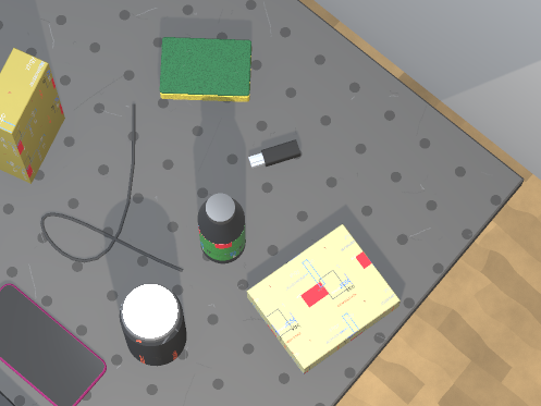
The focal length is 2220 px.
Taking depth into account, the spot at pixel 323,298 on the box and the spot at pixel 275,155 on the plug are 0.17 metres apart.
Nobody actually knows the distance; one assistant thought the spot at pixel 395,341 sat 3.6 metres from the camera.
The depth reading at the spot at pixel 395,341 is 3.28 metres.
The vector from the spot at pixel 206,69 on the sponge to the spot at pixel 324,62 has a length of 0.13 metres.
